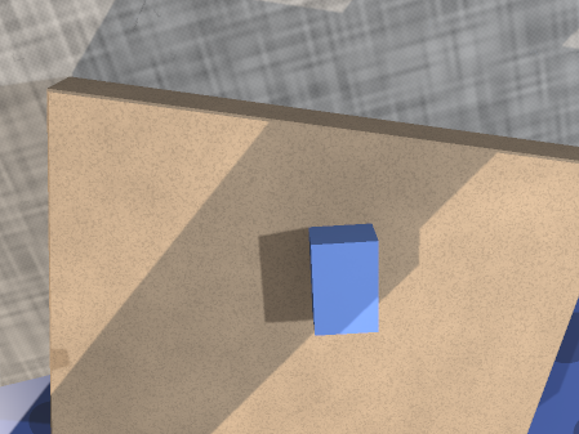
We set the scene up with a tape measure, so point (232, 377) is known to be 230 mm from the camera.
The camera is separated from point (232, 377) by 230 mm.
